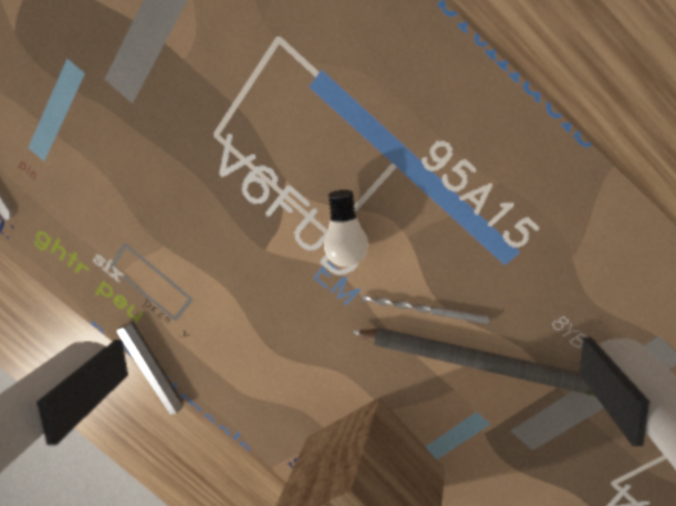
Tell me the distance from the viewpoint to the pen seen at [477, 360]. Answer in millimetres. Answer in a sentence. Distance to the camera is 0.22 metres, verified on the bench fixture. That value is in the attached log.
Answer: It's 220mm.
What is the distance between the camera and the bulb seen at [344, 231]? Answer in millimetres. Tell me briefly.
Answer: 203mm.
